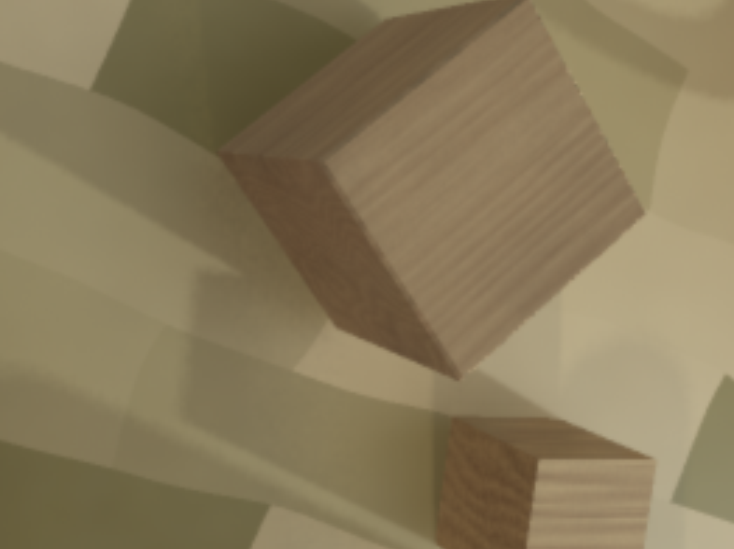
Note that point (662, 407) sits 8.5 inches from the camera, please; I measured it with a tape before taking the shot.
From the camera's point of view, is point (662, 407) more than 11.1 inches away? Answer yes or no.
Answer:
No.
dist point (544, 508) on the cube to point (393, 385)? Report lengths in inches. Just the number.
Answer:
1.3
